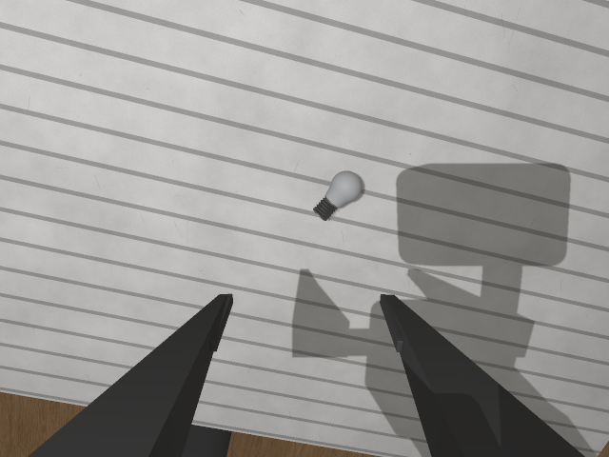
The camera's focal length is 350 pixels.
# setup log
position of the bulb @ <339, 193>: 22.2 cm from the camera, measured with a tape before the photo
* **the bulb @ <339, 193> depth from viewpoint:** 22.2 cm
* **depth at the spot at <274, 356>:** 28.6 cm
